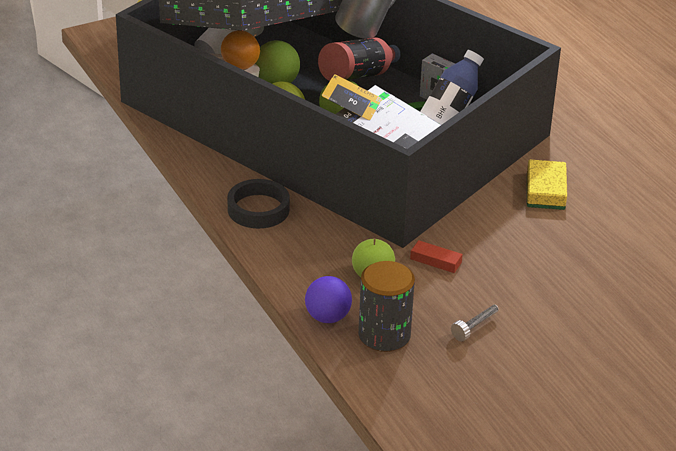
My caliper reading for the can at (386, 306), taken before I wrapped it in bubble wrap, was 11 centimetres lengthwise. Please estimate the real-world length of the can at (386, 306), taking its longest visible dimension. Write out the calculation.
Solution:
True size = 11.0 cm (your figure)
Answer: 11.0 cm
